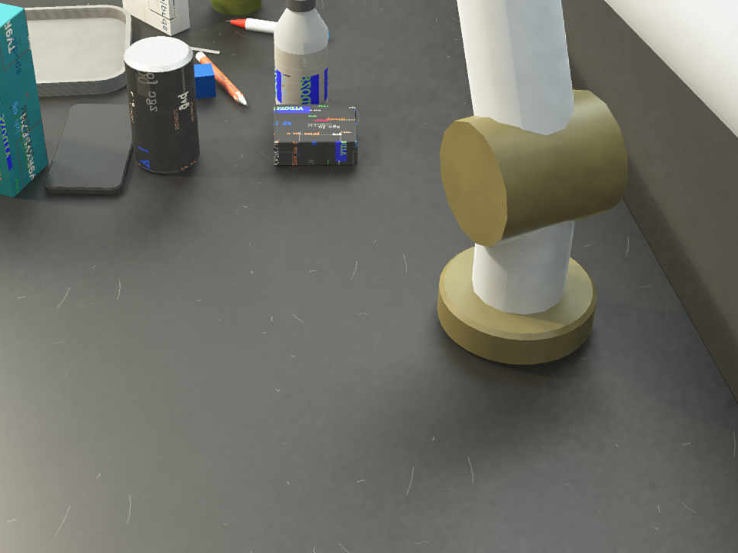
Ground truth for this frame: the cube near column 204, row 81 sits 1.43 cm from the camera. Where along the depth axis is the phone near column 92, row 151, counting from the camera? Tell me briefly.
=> Its depth is about 1.34m.
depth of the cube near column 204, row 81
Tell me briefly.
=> It looks closer to 1.43m, so I'd double-check that 1.43 cm.
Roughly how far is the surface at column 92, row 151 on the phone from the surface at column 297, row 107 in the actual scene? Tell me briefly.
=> Close to 0.21m.
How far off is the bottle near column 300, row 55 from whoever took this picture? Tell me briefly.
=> It's 1.36m away.
